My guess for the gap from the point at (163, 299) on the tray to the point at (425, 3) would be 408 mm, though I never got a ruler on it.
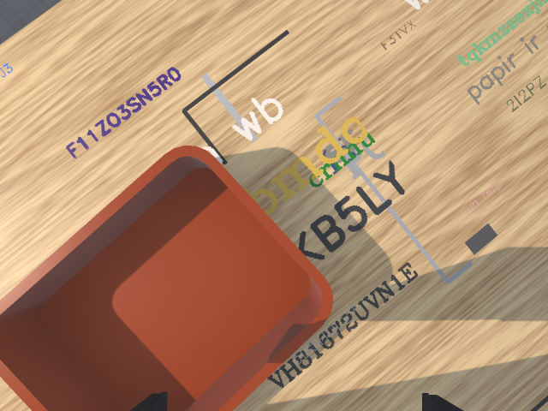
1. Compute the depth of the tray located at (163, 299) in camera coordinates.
The tray located at (163, 299) sits 171 mm from the camera.
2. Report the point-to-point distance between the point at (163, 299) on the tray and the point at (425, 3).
The segment joining the point at (163, 299) on the tray and the point at (425, 3) has a length of 212 mm.
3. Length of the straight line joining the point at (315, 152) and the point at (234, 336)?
The straight-line distance between the point at (315, 152) and the point at (234, 336) is 105 mm.
